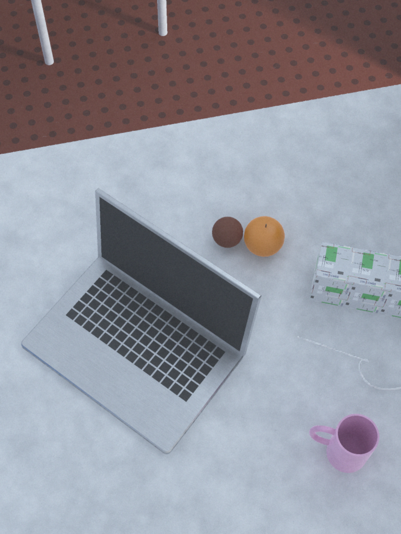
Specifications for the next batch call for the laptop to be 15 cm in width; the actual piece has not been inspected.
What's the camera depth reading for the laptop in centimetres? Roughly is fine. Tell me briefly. Depth: 149 cm.
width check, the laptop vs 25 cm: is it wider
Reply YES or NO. YES
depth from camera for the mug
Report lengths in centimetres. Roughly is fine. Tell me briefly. Maybe 142 cm.
